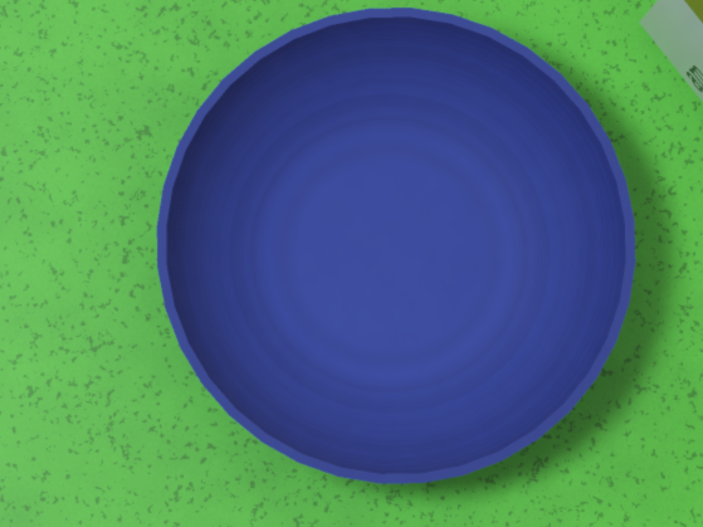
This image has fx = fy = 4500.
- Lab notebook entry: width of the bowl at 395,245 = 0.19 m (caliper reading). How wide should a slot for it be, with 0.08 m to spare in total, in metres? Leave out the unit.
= 0.27
